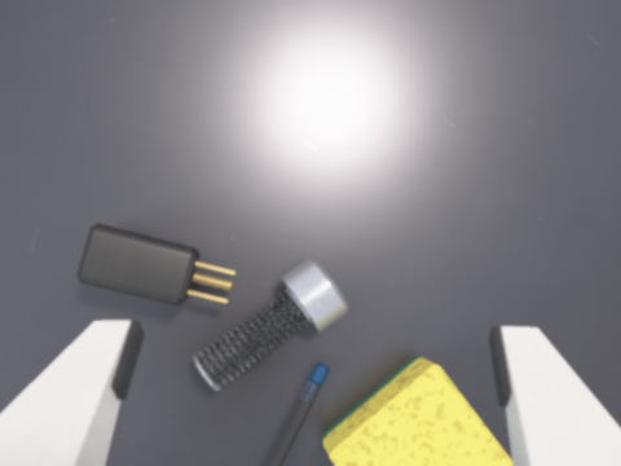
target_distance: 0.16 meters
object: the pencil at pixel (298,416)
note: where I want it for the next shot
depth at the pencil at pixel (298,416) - 0.306 meters
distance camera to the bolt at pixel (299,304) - 0.29 meters
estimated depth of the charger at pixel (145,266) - 0.272 meters
